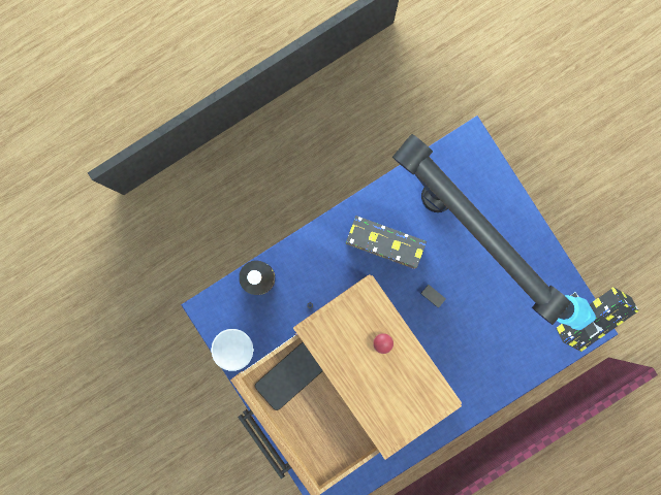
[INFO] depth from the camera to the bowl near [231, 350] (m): 5.41
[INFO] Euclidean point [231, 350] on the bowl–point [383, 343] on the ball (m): 0.57
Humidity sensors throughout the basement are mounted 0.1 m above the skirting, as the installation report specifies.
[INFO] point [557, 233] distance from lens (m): 6.11
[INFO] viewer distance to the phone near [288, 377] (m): 5.12
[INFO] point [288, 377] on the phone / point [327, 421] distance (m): 0.13
